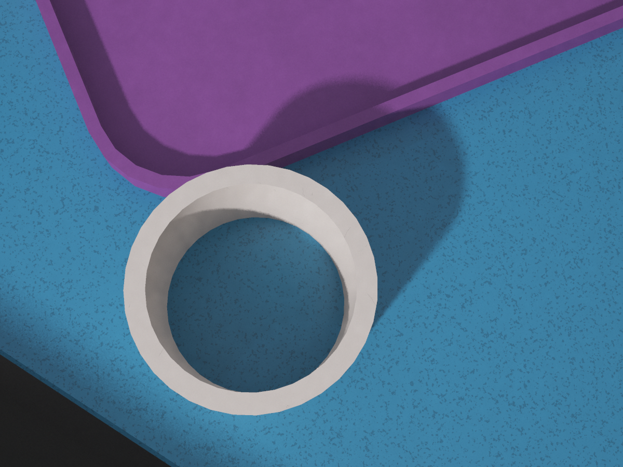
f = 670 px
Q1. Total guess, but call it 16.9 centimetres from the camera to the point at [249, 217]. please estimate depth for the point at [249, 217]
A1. 29.4 centimetres

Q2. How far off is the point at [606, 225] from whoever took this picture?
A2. 30.2 centimetres

